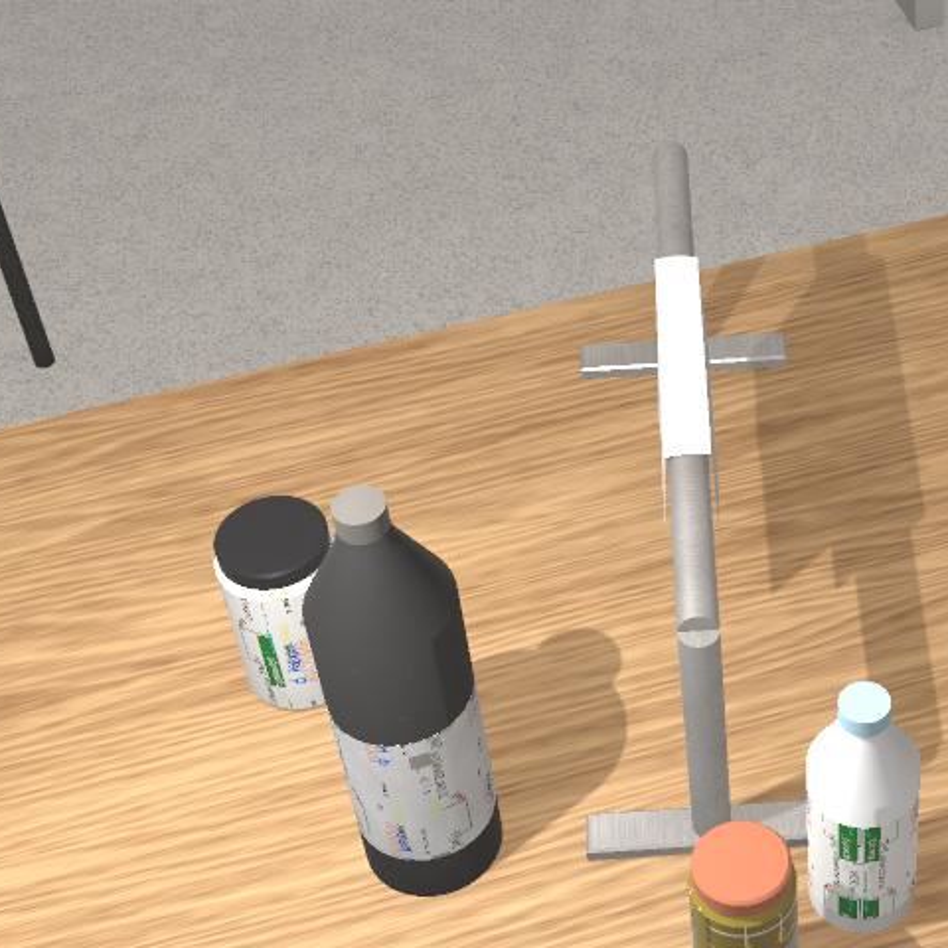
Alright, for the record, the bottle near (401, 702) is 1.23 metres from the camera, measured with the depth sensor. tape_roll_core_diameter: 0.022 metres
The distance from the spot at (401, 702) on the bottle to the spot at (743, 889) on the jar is 0.22 metres.
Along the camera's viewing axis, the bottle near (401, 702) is 1.23 metres out.
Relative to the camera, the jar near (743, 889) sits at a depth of 1.22 metres.
